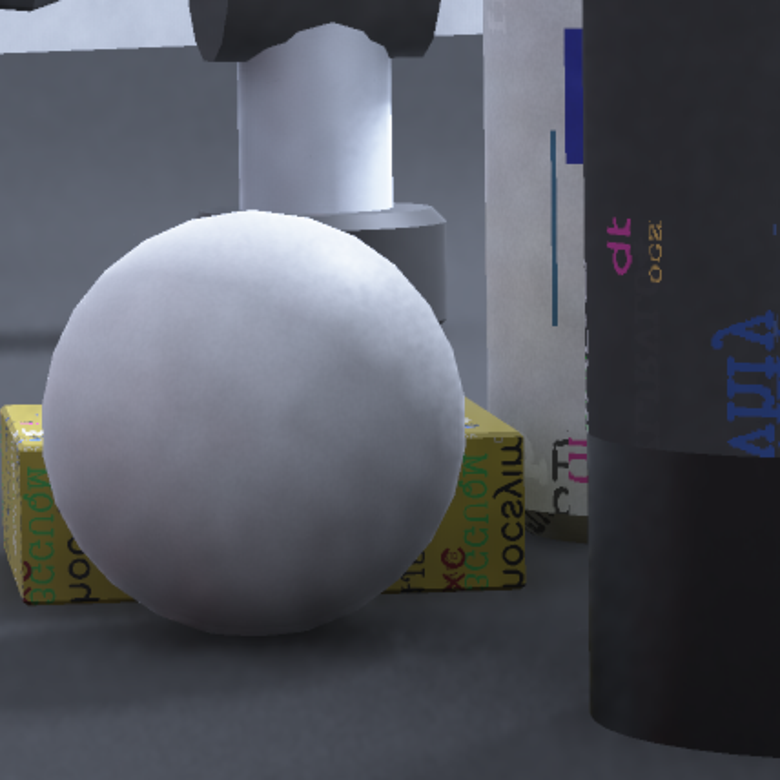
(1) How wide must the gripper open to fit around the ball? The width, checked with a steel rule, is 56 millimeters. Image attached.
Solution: 56 millimeters wide.
